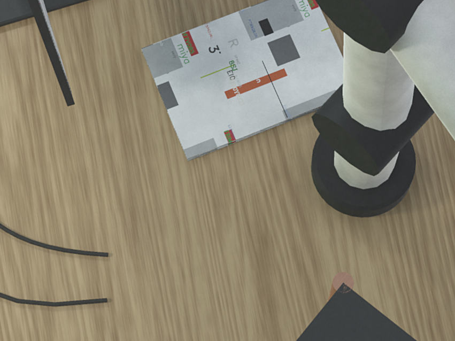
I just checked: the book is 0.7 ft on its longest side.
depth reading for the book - 5.8 ft.
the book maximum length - 0.7 ft.
